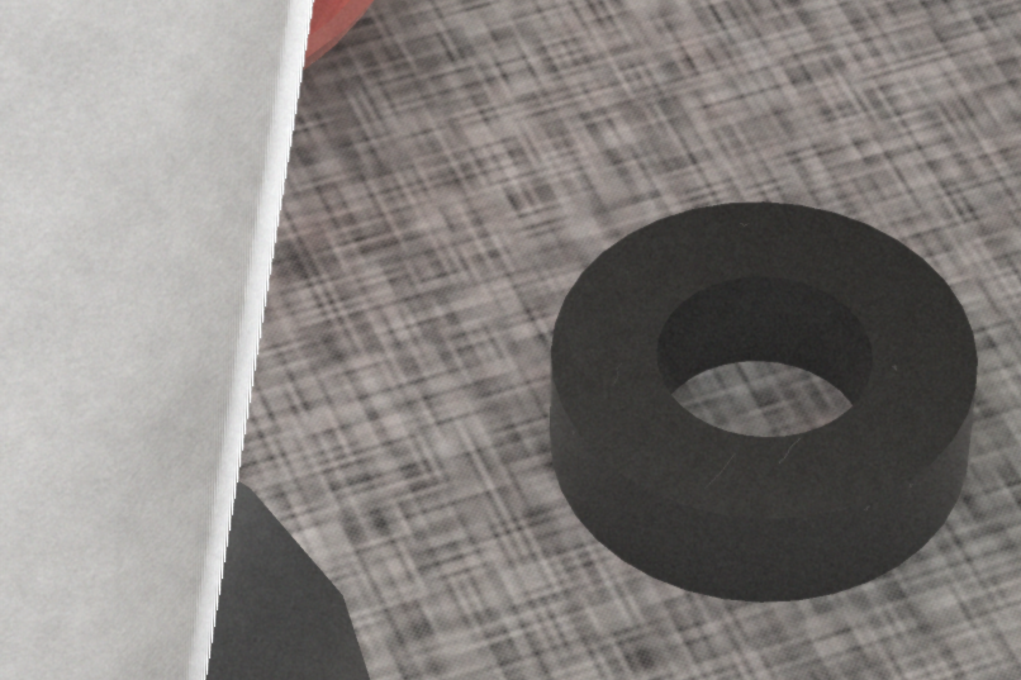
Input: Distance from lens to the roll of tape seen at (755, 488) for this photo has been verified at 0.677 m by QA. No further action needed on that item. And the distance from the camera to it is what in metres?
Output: 0.677 m
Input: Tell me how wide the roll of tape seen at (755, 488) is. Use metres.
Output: about 0.061 m
